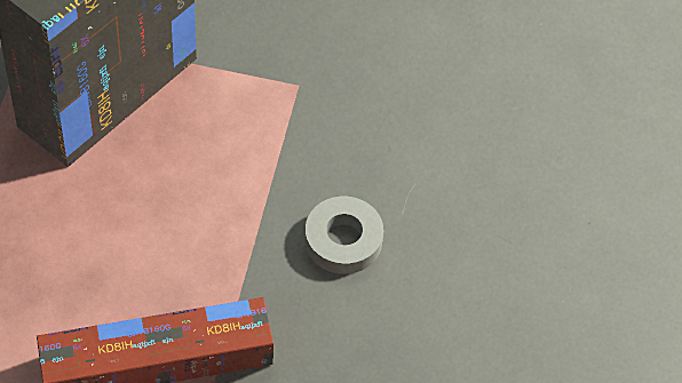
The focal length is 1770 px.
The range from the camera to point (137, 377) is 1.48 metres.
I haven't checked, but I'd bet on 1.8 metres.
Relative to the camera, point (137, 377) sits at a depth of 1.48 metres.
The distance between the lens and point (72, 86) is 1.52 metres.
